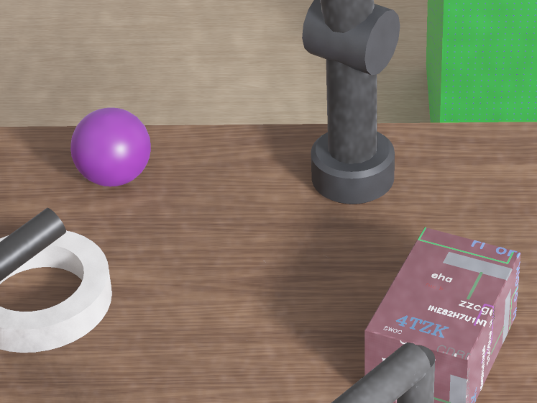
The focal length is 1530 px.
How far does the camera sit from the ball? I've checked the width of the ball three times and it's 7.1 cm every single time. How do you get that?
Actual size = 7.1 cm (your figure)
Edges: (82, 175), (138, 119)
Size in the image = sqrt((138 - 82)**2 + (175 - 119)**2) = 79 px
Depth = focal length * actual size / size in the image = 1530 * 7.1 / 79 = 137.5 cm
